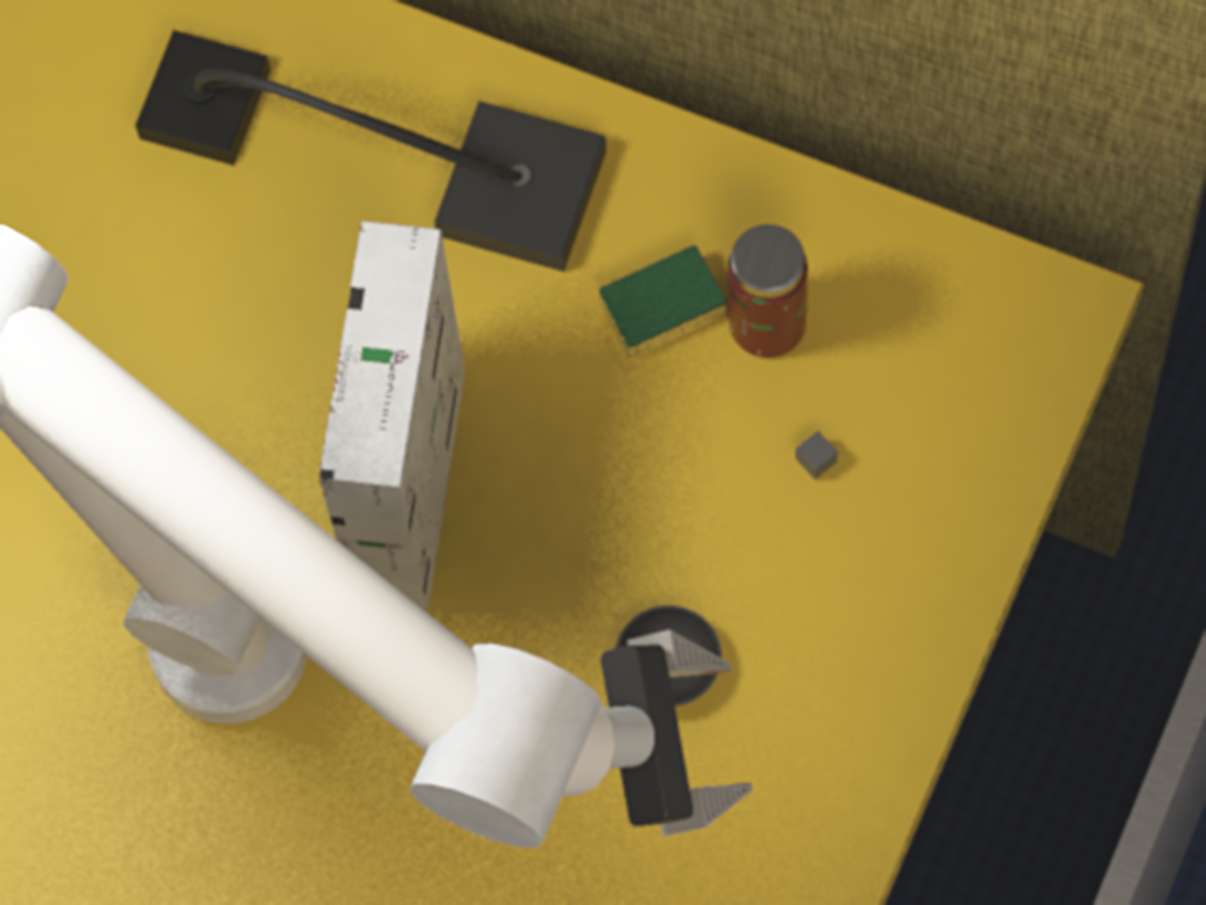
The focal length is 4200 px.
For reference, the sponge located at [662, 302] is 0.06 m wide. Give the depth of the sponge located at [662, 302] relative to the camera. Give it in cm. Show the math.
Real span ~ 6.0 cm, as given
Opposite edges: (646, 266), (679, 336)
Span in the image = sqrt((679 - 646)**2 + (336 - 266)**2) = 77 px
Distance from the camera = focal length * real span / span in the image = 4200 * 6.0 / 77 = 327.3 cm
